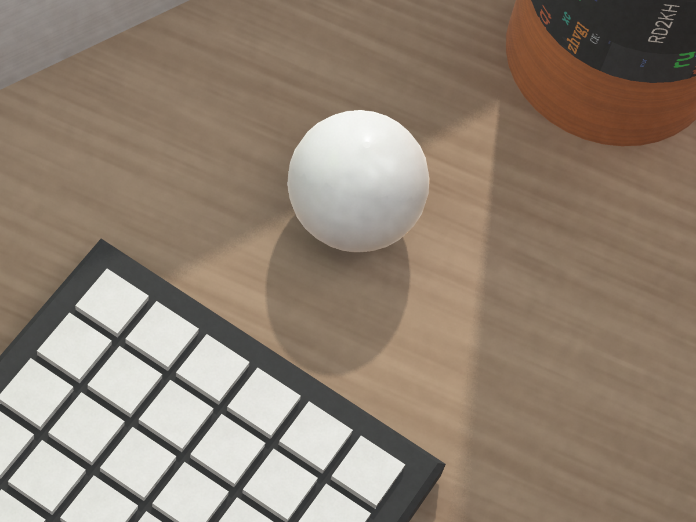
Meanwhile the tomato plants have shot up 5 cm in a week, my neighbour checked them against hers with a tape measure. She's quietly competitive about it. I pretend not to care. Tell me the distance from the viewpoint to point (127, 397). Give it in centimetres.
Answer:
55.9 cm or so.
